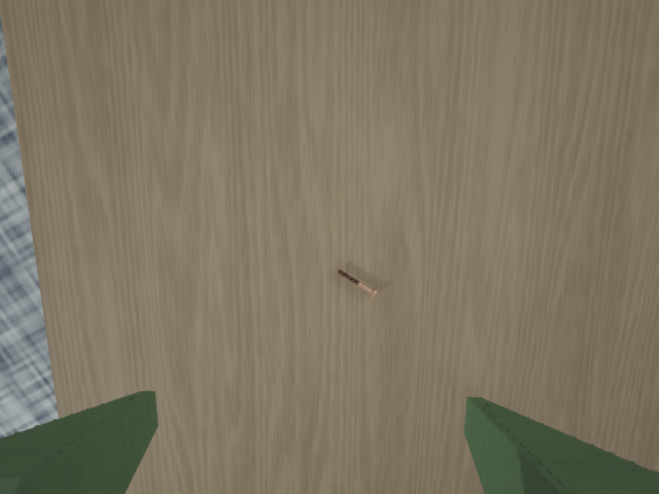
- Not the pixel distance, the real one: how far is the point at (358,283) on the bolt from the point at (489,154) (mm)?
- 105 mm
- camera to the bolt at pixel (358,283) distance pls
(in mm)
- 233 mm
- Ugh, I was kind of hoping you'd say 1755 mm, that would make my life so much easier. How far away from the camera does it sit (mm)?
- 233 mm
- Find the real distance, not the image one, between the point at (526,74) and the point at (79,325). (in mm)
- 300 mm
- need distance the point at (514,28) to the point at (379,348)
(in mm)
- 196 mm
